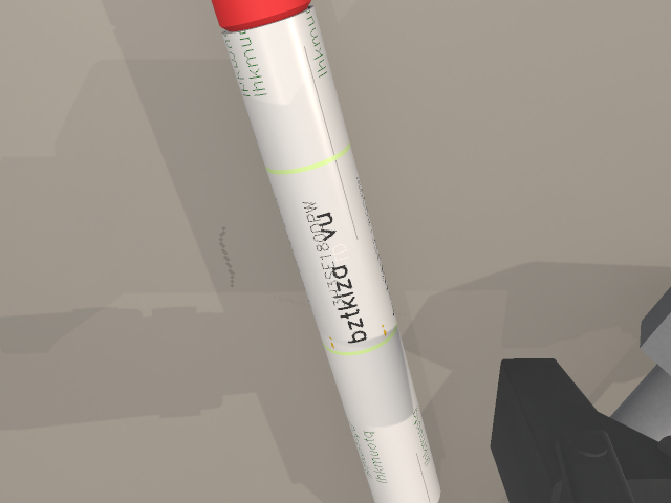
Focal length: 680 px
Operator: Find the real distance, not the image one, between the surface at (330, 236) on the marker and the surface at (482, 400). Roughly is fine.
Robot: 6cm
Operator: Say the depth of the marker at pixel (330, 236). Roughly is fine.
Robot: 11cm
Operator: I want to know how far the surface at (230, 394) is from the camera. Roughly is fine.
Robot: 14cm
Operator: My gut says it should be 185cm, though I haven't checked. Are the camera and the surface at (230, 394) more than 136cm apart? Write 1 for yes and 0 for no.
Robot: 0
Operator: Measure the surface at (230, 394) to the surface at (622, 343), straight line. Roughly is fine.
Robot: 8cm
